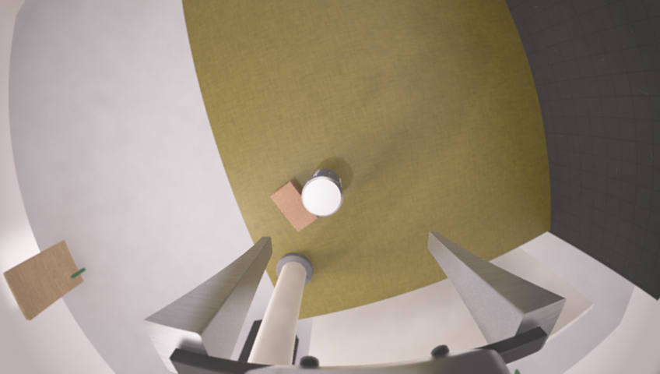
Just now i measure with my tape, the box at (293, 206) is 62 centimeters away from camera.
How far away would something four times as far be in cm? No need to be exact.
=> 248
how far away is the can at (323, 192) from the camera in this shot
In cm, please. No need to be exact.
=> 52
